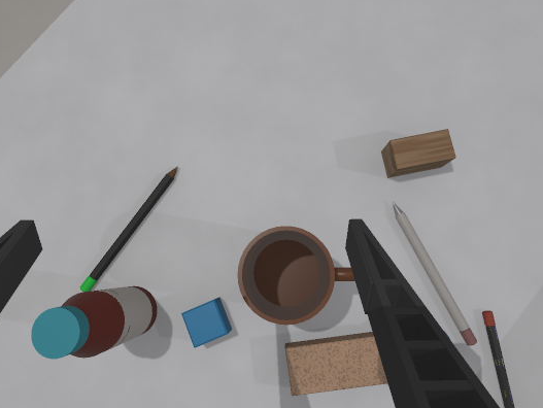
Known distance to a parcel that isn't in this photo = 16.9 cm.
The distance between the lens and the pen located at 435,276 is 38 cm.
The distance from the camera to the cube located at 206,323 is 36.1 cm.
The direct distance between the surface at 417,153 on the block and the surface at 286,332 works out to 19.2 cm.
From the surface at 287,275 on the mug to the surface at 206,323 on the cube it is 8.2 cm.
